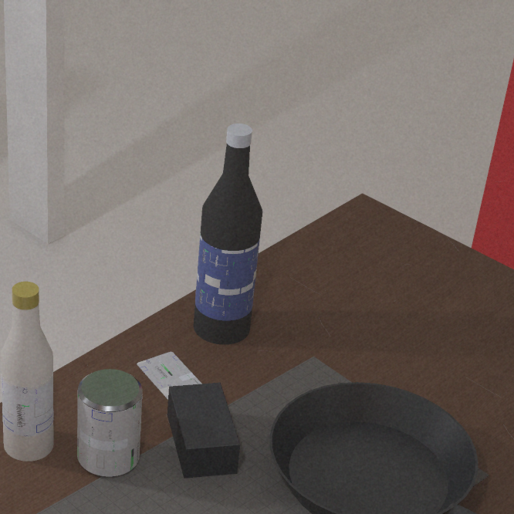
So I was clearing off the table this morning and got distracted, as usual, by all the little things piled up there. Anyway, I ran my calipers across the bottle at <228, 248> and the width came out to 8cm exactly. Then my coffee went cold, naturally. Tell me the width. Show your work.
Real size = 8.0 cm (your figure)
No estimate is needed, so the answer is 8.0 cm.
